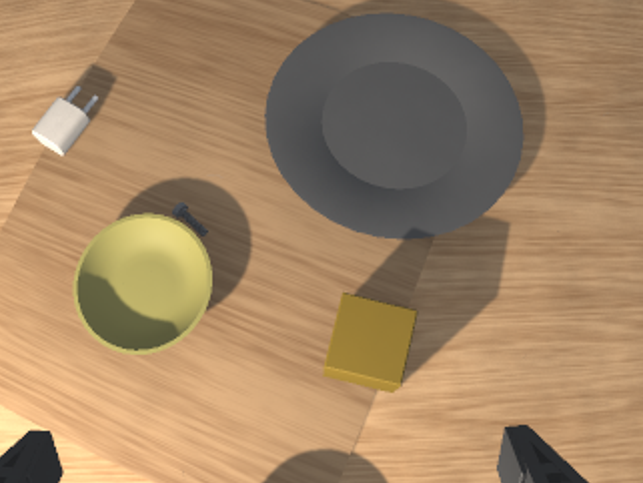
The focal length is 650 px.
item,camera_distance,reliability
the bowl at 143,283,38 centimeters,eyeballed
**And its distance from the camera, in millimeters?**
~439 millimeters

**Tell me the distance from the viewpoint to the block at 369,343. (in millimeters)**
~383 millimeters

